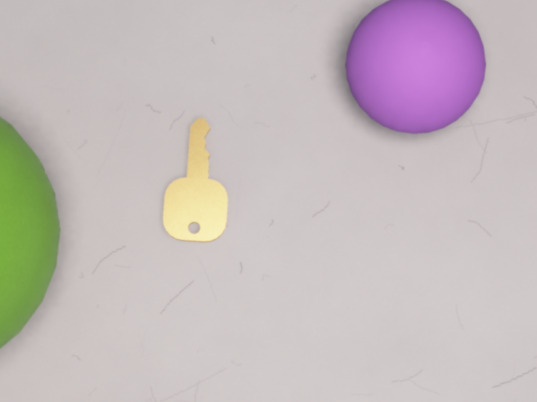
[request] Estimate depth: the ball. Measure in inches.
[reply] 14.9
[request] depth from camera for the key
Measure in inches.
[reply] 16.2
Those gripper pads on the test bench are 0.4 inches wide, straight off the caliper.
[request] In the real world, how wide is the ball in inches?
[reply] 1.6
